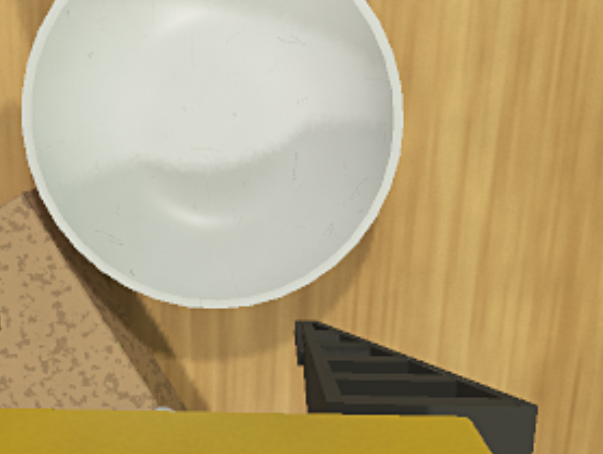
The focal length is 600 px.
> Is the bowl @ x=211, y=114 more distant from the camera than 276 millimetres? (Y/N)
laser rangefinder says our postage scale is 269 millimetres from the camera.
N.
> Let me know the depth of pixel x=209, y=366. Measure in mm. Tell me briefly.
Pixel x=209, y=366 sits 244 millimetres from the camera.
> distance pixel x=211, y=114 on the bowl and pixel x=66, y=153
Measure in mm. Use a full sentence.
From pixel x=211, y=114 on the bowl to pixel x=66, y=153 it is 54 millimetres.
